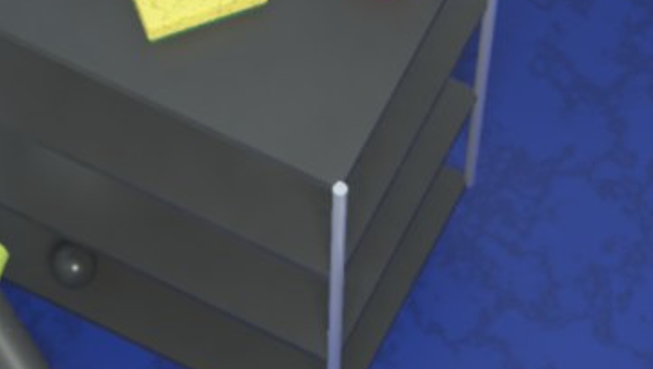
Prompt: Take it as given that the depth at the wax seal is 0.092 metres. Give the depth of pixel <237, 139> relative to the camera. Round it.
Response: That's 2.7 metres.

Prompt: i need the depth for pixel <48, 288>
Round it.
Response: 3.3 metres or so.

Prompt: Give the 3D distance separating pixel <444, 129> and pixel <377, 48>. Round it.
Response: roughly 0.4 metres

